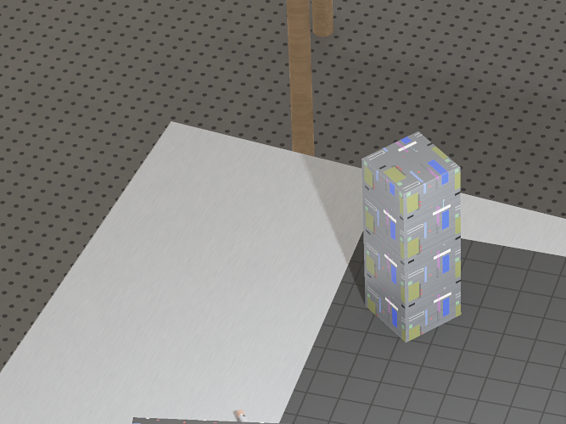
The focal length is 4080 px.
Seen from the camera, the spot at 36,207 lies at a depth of 5.31 meters.
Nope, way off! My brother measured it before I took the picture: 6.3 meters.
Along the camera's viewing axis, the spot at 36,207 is 6.3 meters out.
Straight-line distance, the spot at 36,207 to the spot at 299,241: 1.34 meters.
